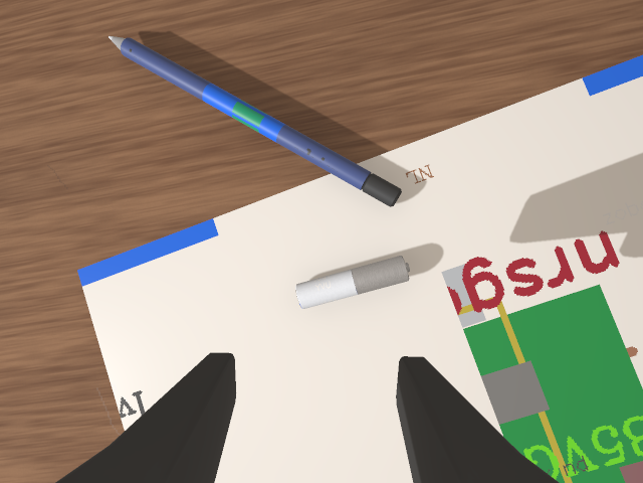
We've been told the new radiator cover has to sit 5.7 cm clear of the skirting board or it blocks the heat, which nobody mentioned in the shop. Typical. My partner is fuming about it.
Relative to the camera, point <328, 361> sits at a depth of 16 cm.
